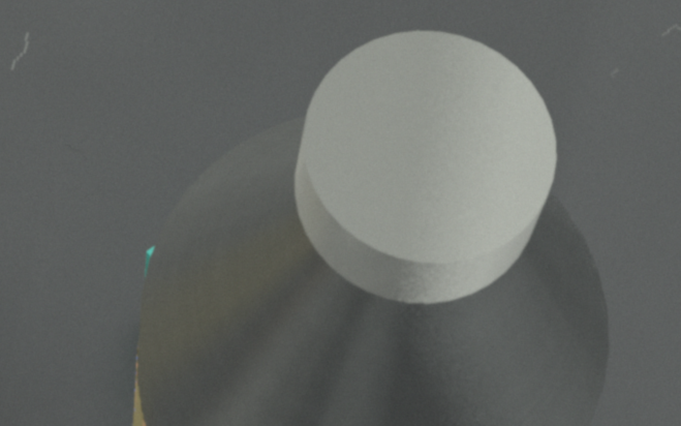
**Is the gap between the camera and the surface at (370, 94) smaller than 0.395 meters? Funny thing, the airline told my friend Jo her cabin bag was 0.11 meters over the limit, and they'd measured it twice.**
Yes.

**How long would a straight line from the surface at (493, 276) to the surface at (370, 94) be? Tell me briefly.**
Looks like 0.027 meters.

